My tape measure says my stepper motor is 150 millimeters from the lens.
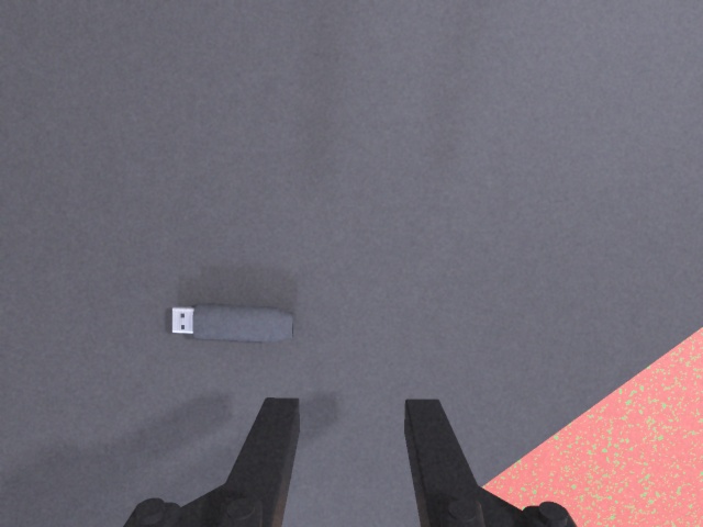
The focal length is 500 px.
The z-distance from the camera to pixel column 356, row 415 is 164 millimeters.
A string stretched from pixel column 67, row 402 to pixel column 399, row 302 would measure 111 millimeters.
